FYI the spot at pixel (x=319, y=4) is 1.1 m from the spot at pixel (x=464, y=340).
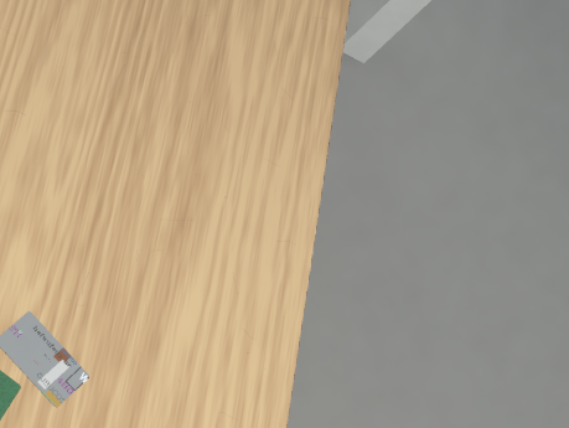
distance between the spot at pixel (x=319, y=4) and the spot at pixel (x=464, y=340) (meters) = 1.1
